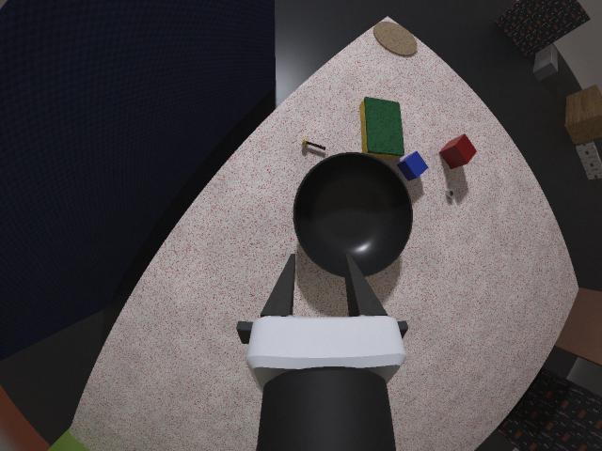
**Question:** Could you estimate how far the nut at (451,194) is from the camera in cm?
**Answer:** 38.3 cm.

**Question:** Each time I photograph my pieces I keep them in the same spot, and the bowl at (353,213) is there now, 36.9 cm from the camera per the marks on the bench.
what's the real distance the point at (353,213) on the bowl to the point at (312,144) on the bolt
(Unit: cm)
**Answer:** 12.5 cm.

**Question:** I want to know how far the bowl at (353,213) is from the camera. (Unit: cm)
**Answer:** 36.9 cm.

